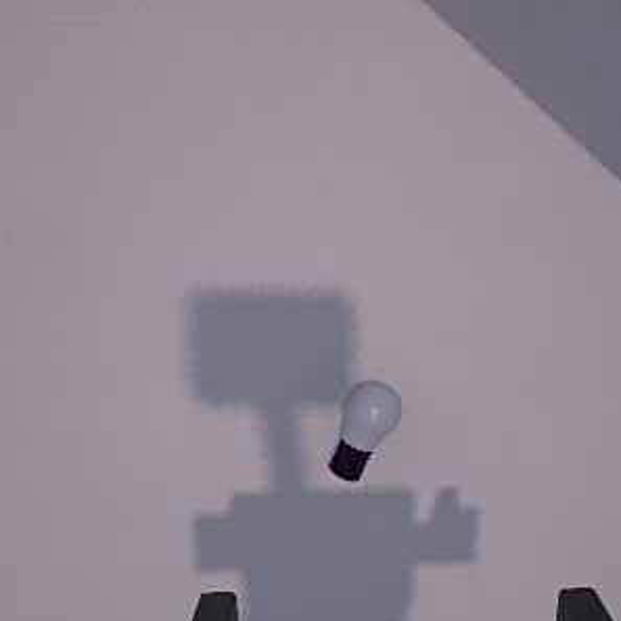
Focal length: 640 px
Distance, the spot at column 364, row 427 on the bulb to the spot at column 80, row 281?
0.117 meters.
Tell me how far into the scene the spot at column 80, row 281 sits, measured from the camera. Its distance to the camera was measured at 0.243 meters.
0.243 meters.
